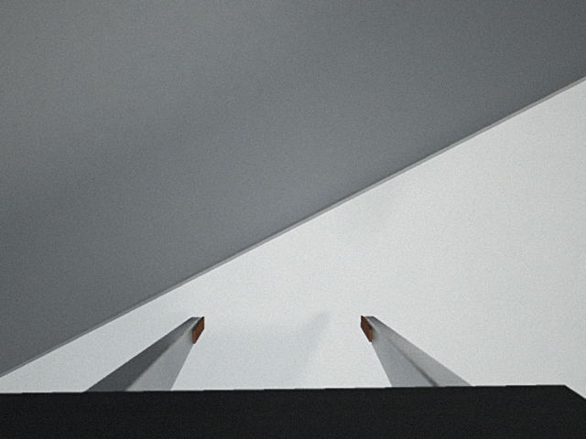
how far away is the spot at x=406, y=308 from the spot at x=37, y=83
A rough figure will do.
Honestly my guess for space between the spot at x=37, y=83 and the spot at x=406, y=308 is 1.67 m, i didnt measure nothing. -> 1.38 m
